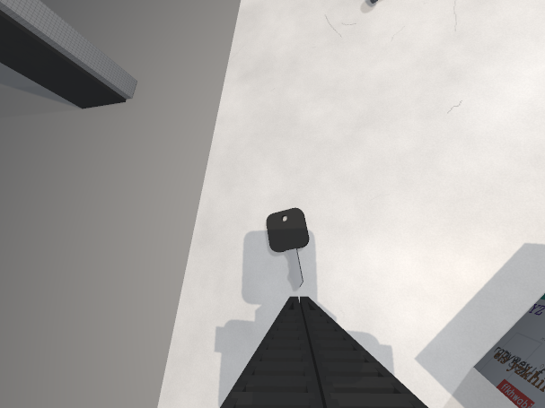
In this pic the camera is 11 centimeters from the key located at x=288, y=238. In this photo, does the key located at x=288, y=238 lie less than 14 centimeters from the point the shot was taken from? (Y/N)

Y

